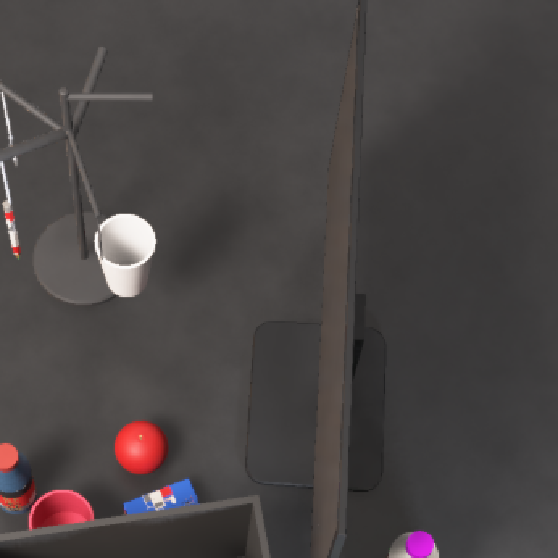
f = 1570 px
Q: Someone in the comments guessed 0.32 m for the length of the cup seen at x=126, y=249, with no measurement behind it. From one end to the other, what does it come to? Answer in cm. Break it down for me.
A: Distance: about 184.4 cm
Edge pixels: (127, 215), (127, 295)
Apparent size = 295 - 215 = 80 px
Real size = distance * apparent size / focal length = 184.4 * 80 / 1570 = 9.4 cm
